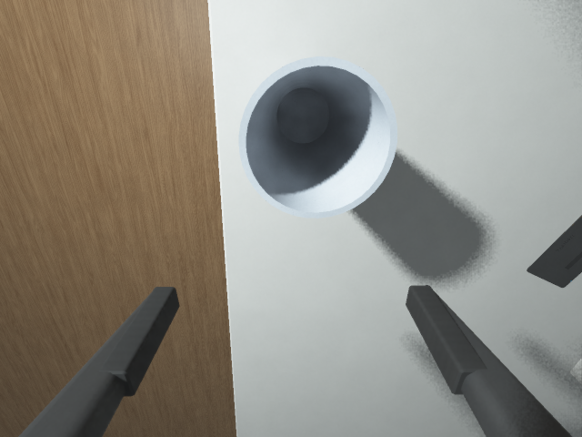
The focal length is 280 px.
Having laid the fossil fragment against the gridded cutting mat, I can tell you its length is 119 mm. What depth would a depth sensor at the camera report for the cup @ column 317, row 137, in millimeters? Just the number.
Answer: 223
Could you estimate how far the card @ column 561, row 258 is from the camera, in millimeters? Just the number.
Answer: 282
